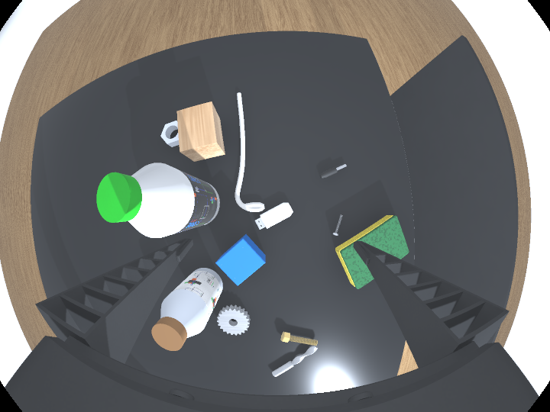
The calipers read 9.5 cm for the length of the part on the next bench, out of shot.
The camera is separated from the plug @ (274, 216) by 26 cm.
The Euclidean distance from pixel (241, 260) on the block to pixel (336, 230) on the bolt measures 13 cm.
